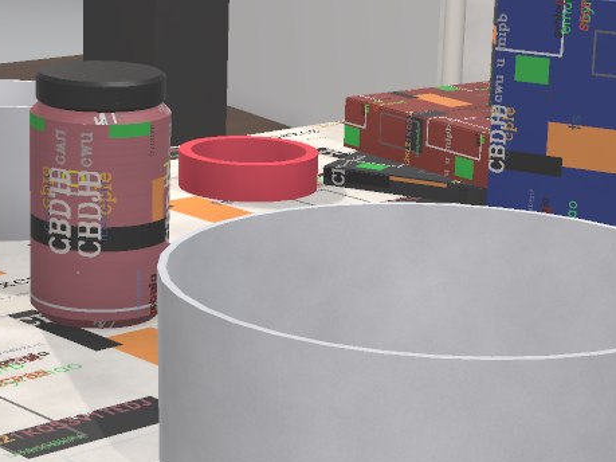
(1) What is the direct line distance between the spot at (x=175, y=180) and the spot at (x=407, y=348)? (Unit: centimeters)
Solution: 54.1
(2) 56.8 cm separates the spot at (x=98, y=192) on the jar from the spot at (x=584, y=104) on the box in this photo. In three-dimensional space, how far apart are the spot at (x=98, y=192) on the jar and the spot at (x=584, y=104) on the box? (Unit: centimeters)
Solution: 56.8
